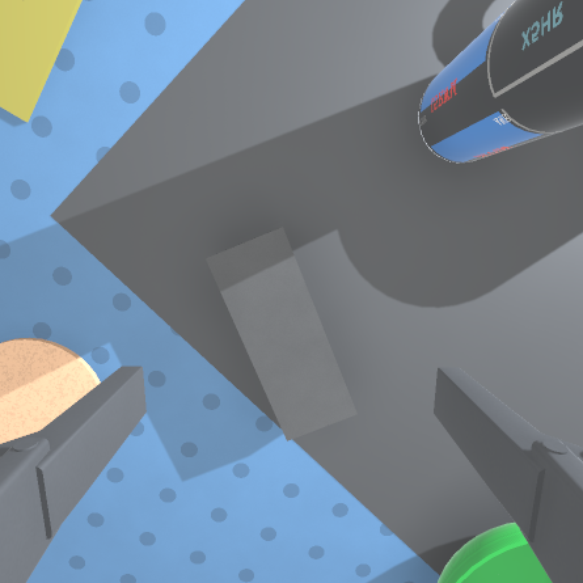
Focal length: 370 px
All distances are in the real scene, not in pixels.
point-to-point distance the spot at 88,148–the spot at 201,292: 104 millimetres
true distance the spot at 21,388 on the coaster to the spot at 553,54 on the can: 308 millimetres
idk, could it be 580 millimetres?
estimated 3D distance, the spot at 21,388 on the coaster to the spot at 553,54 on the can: 308 millimetres
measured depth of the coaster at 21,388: 235 millimetres
